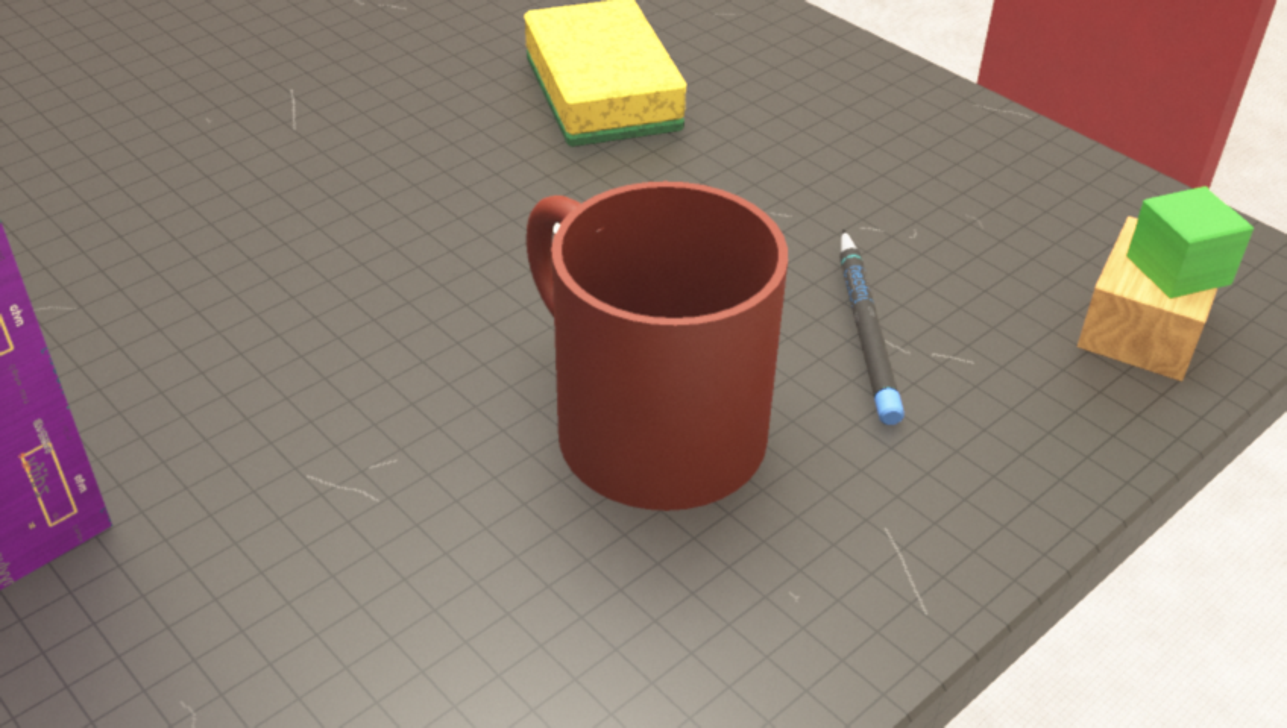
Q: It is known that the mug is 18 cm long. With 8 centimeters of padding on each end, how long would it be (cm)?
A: That comes to 34 centimeters.
